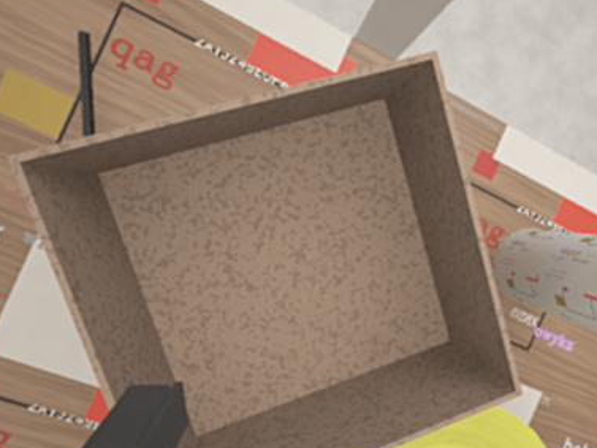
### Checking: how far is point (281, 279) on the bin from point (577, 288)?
0.173 meters

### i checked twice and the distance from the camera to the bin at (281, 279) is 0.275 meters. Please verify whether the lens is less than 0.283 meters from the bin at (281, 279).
yes

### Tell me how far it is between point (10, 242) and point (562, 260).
0.294 meters

